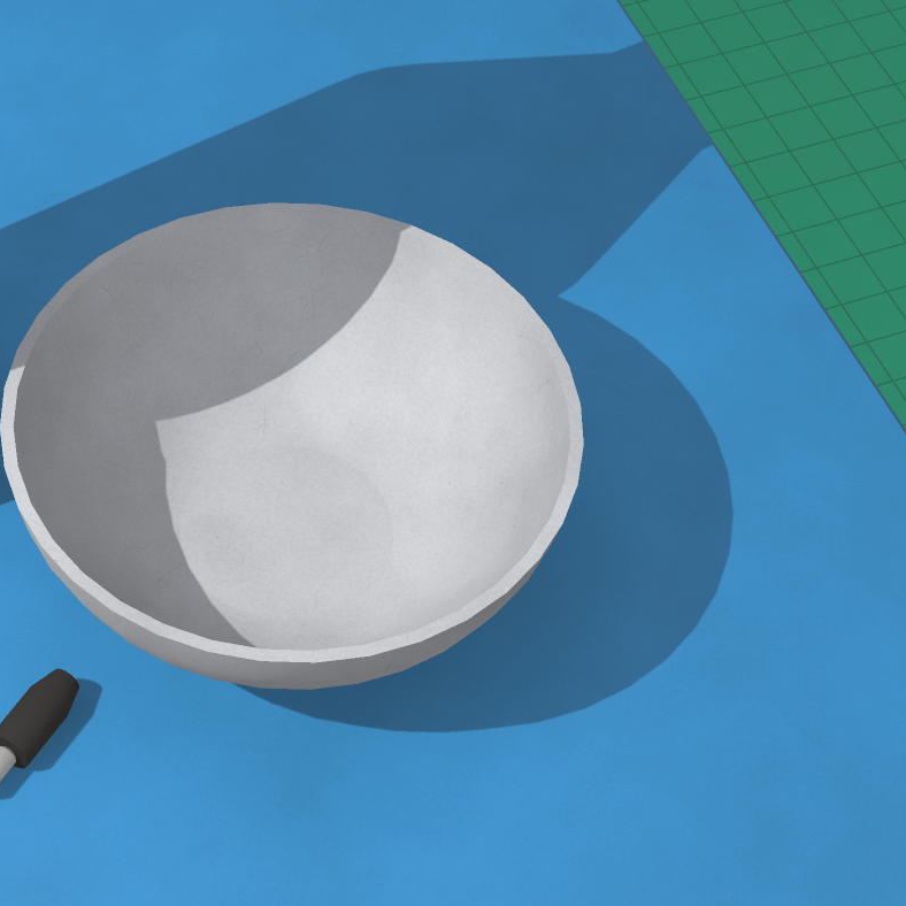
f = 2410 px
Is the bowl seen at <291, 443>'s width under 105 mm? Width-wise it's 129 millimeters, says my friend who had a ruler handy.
No.
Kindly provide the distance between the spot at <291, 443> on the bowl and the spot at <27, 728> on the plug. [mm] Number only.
104
